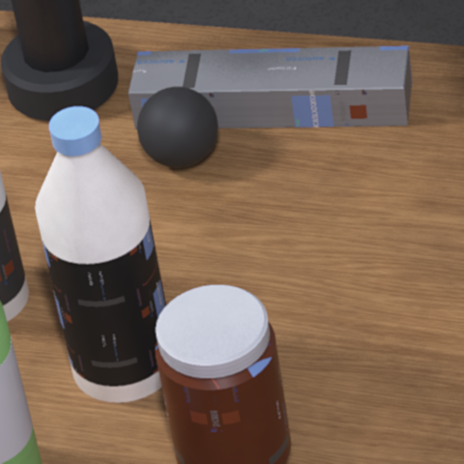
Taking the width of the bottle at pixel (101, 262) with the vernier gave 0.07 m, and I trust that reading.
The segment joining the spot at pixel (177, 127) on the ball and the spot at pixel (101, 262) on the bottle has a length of 0.23 m.
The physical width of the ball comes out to 0.06 m.
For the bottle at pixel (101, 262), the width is 0.07 m.
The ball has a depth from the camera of 1.85 m.
